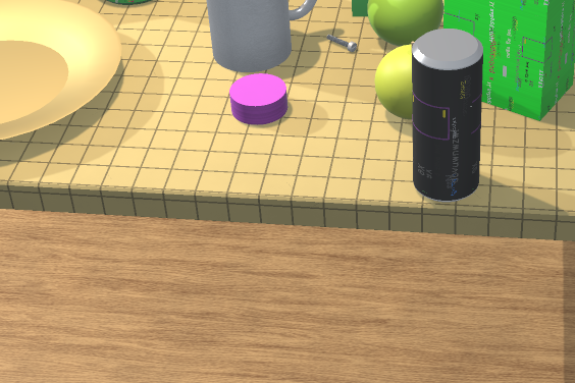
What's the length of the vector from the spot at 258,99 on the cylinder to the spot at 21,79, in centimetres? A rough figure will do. 23 cm
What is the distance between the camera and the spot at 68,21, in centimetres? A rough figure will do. 122 cm
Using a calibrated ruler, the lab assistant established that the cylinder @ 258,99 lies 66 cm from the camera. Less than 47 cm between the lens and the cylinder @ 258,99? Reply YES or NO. NO
